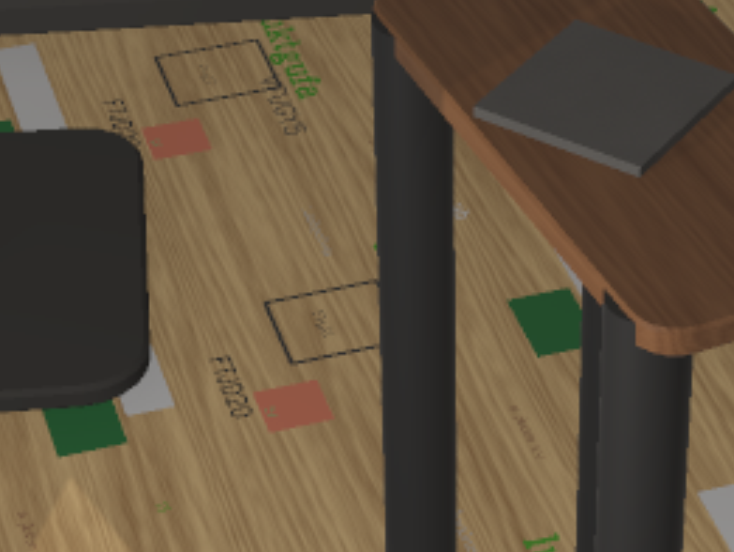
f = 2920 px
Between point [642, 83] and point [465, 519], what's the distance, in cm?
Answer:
31.9
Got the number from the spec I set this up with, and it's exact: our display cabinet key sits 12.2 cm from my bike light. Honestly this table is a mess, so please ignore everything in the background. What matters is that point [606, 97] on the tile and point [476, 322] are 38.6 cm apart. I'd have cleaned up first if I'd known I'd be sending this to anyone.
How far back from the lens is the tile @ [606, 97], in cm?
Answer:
72
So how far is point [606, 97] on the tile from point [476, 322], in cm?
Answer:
38.6
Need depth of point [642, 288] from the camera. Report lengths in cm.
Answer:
66.2
